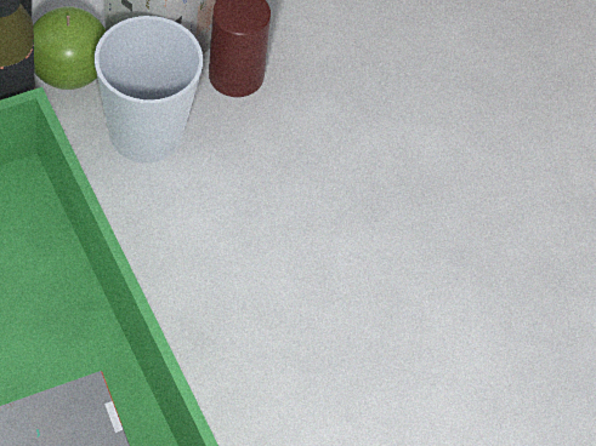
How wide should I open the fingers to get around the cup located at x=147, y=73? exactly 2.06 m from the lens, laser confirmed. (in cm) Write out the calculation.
Distance = 206.0 cm, as given
Edges: (101, 98), (198, 79)
Apparent span = √((198 - 101)² + (98 - 79)²) = 99 px
Focal length ≈ 2780 px
Physical span = distance · apparent span / focal length = 206.0 · 99 / 2780 = 7.3 cm
